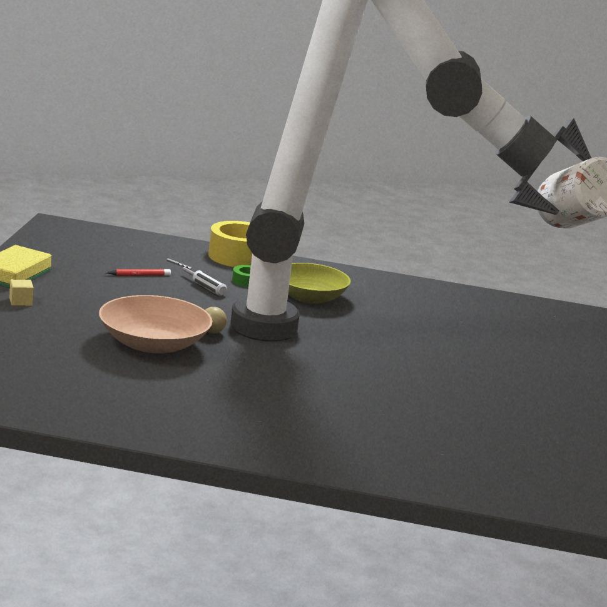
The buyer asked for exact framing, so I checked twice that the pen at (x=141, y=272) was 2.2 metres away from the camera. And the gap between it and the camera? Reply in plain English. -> It's 2.2 metres.
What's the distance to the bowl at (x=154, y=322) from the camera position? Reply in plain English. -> It's 2.02 metres away.
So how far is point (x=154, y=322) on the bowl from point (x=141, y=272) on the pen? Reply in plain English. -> Straight line: 0.2 metres.
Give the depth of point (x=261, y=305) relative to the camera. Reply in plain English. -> 2.02 metres.
